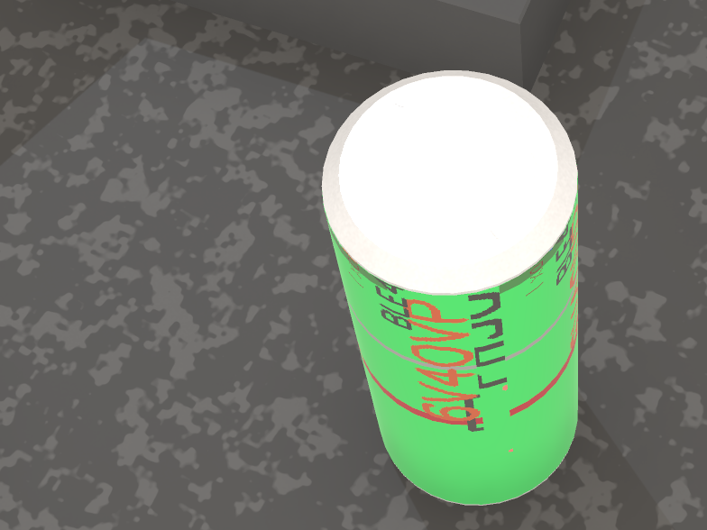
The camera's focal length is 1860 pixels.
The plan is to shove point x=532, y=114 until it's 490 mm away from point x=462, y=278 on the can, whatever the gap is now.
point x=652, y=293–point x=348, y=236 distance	157 mm
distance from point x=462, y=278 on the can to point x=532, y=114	40 mm
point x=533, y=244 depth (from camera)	373 mm
